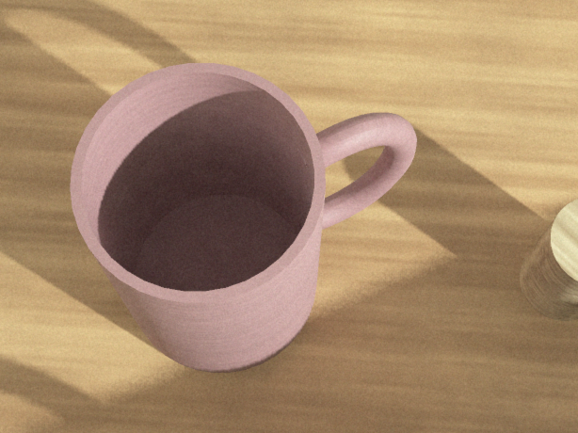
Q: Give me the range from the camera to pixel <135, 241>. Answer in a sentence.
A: The depth of pixel <135, 241> is 37.3 cm.
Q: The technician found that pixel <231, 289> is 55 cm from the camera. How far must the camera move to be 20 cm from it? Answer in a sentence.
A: Going by the figure you gave, it's 35 cm.
